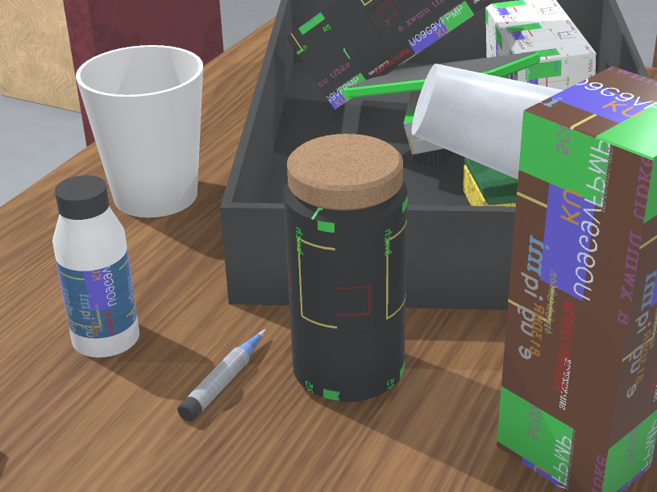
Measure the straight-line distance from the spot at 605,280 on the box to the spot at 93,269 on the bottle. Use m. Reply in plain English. About 0.304 m, straight-line.
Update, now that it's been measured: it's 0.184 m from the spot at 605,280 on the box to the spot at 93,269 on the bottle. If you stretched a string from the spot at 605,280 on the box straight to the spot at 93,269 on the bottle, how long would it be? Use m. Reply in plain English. 0.184 m
